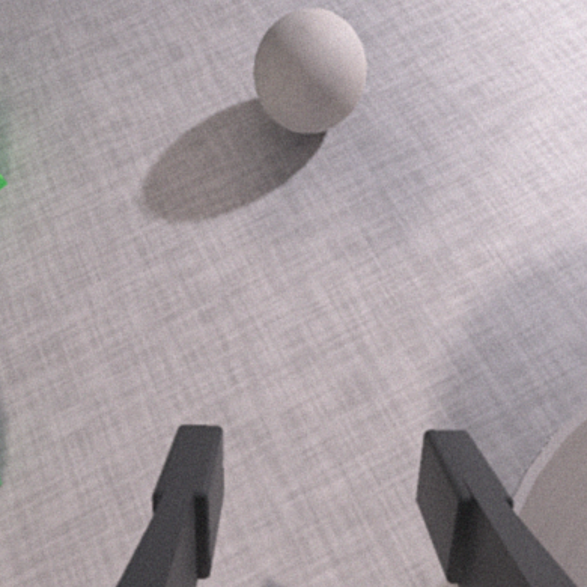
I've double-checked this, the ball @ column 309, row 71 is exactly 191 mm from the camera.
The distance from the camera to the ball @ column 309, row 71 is 191 mm.
